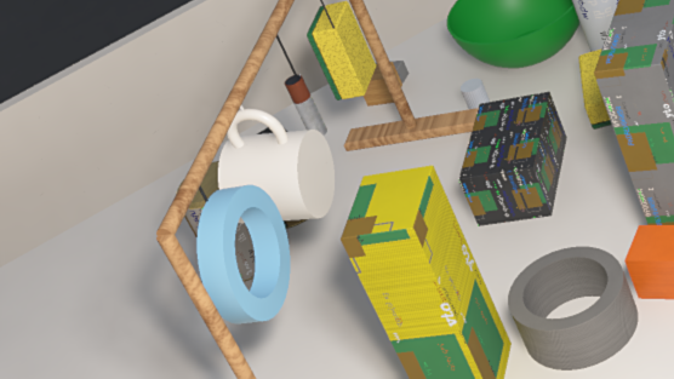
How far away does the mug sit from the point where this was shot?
The camera is 129.4 cm from the mug.
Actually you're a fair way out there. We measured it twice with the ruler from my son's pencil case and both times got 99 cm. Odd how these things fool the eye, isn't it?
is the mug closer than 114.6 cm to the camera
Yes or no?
yes
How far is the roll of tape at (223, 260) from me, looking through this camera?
The camera is 90.6 cm from the roll of tape at (223, 260).
